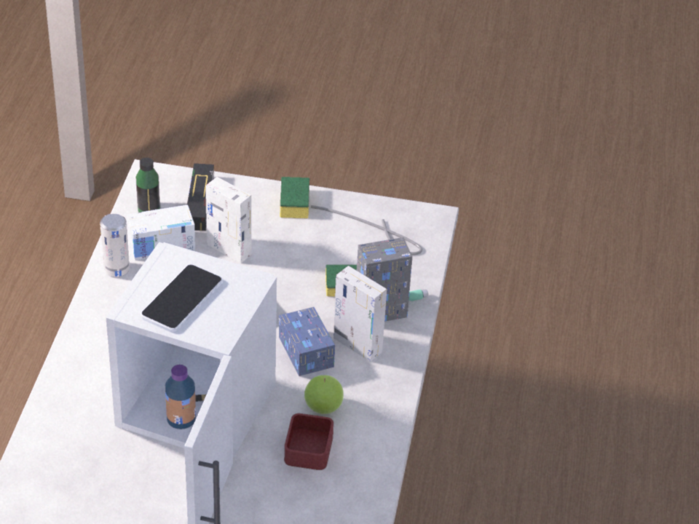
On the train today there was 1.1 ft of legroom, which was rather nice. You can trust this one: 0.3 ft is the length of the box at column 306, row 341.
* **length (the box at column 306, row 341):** 0.3 ft.
